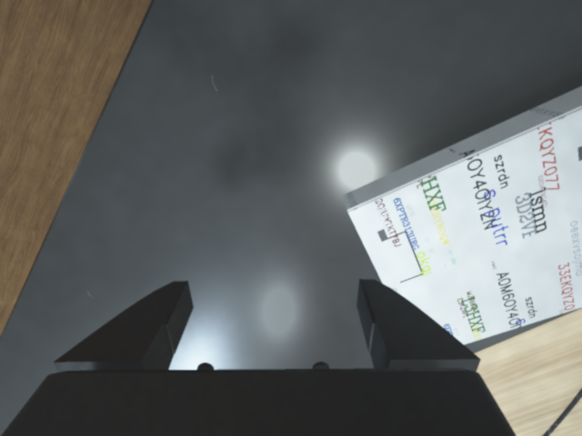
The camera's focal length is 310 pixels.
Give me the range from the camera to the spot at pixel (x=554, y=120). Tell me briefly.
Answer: The spot at pixel (x=554, y=120) is at a depth of 154mm.
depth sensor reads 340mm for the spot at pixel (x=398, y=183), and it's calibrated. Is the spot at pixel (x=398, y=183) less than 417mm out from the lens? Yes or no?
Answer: Yes
